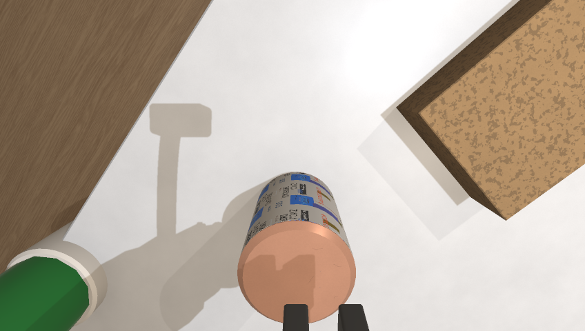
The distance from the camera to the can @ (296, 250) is 18.4 centimetres.
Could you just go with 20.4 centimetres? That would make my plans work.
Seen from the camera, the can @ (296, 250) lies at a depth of 18.4 centimetres.
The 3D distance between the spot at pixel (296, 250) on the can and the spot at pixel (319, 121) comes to 12.9 centimetres.
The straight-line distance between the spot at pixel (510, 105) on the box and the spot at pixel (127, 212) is 33.3 centimetres.
